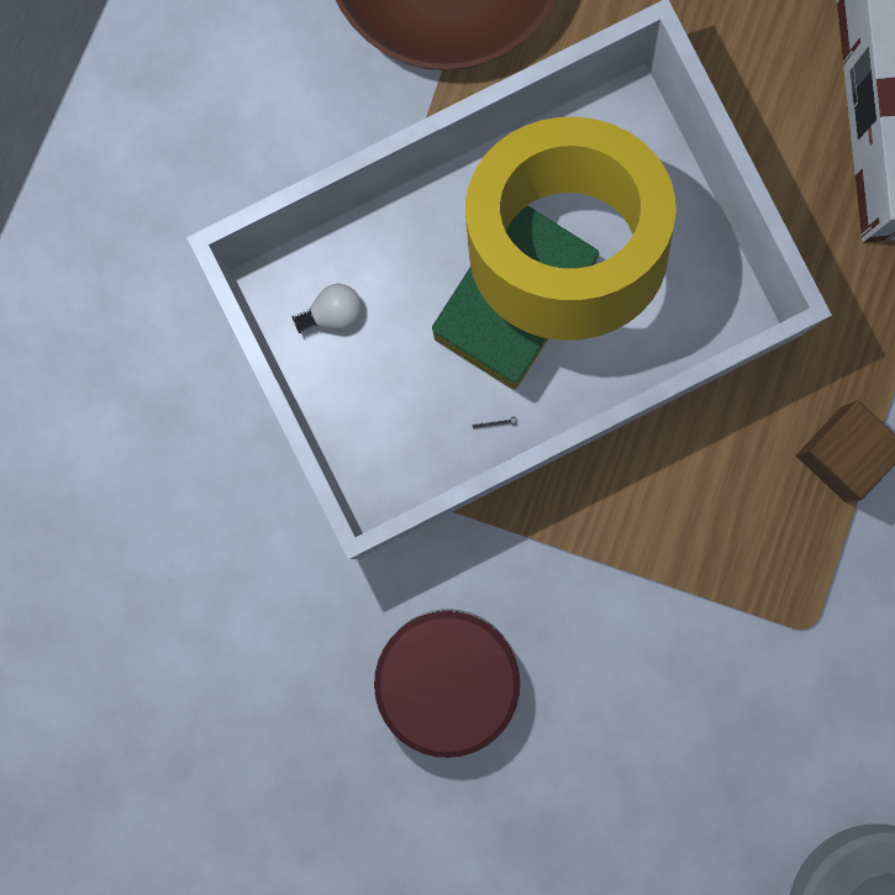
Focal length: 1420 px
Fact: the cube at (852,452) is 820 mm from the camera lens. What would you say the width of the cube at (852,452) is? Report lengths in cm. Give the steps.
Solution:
Distance from the camera = 82.0 cm, as given
Opposite edges: (823, 425), (880, 478)
Size in pixels = √((880 - 823)² + (478 - 425)²) = 78 px
Real size = distance from the camera · size in pixels / focal length = 82.0 · 78 / 1420 = 4.5 cm
